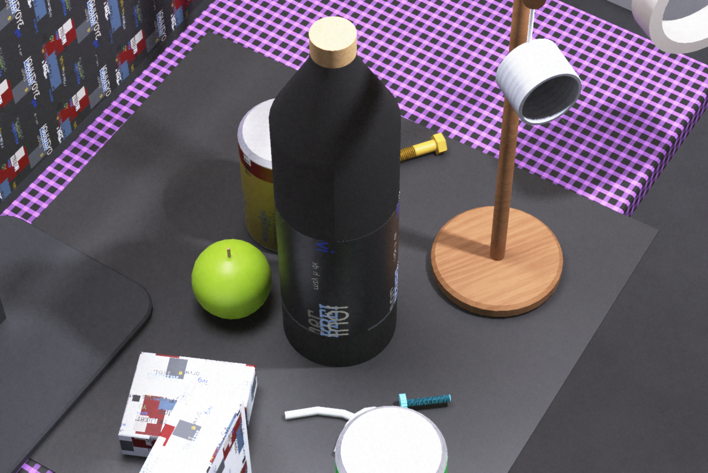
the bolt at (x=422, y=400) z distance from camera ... 48.4 inches
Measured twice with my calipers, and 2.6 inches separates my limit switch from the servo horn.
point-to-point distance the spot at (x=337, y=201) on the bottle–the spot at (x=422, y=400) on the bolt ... 7.9 inches
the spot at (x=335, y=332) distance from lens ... 48.1 inches
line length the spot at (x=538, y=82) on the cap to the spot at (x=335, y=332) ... 14 inches
